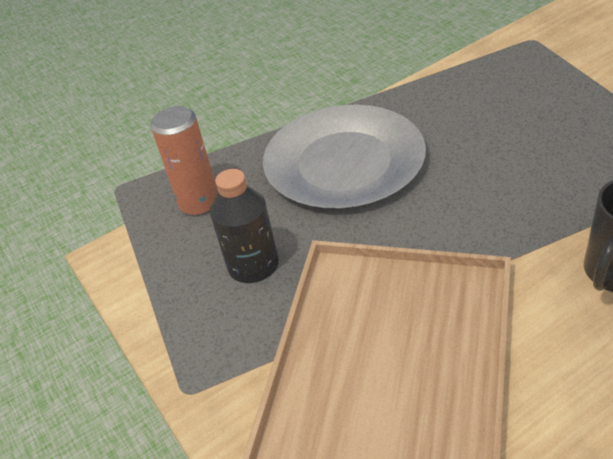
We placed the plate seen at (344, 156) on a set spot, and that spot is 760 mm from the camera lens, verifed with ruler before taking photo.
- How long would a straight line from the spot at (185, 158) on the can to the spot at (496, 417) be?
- About 366 mm.
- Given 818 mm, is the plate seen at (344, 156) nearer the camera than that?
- Yep.
